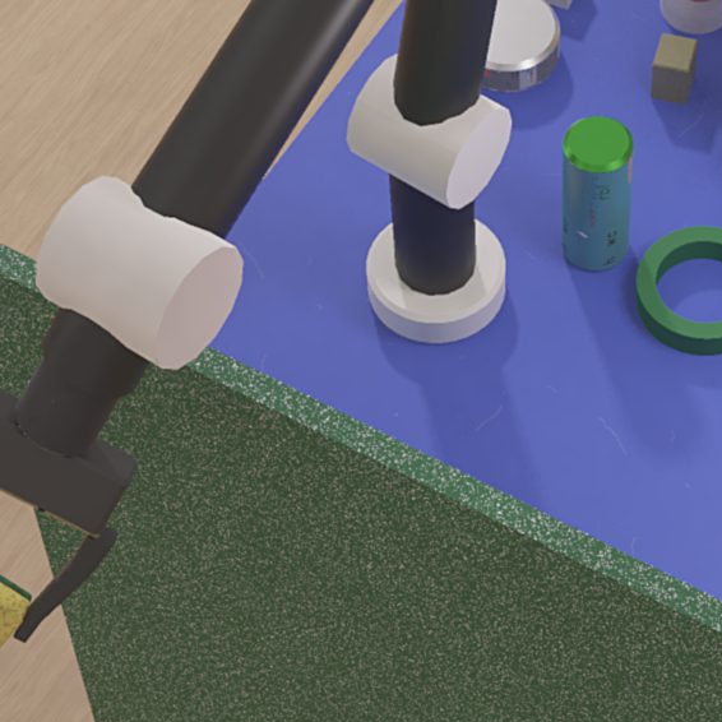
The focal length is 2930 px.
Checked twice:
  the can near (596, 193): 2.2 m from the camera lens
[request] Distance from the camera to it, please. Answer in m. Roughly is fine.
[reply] 2.2 m
